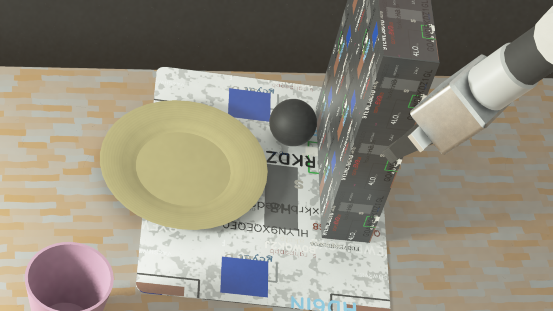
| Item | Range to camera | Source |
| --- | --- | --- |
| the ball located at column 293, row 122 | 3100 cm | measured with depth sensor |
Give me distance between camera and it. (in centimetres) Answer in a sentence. About 146 cm, going by the photo. Is 3100 cm a typo?
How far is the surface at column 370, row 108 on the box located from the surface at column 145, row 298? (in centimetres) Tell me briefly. 31 cm or so.
